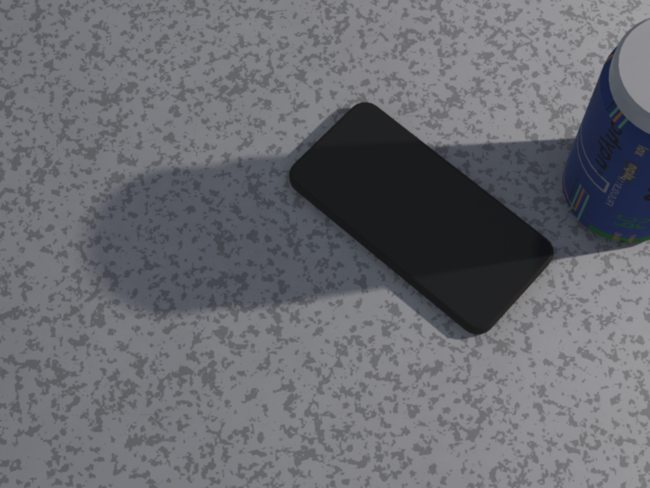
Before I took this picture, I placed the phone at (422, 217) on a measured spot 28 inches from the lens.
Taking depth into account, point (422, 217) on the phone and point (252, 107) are 4.9 inches apart.
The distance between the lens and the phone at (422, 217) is 28 inches.
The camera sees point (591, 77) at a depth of 29.9 inches.
